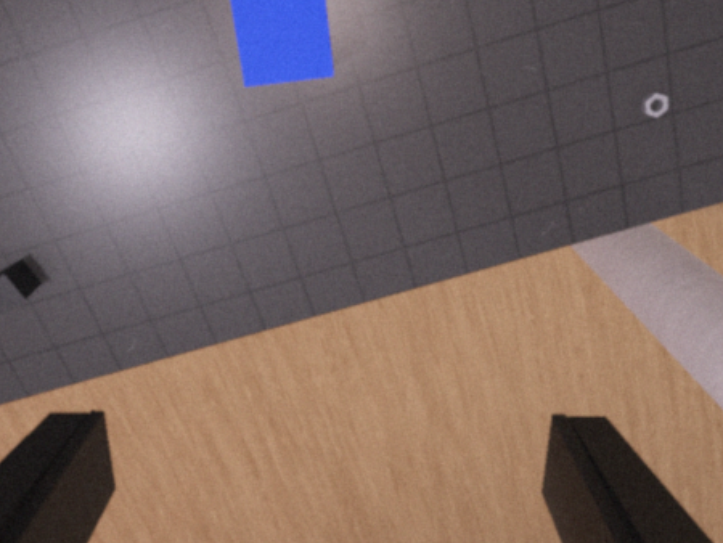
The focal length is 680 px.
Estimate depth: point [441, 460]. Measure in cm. roughly 140.5 cm
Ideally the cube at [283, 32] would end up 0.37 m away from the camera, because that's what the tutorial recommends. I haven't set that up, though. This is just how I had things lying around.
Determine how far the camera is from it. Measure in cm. roughly 35.9 cm
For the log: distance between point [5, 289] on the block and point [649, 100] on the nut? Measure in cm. roughly 42.1 cm
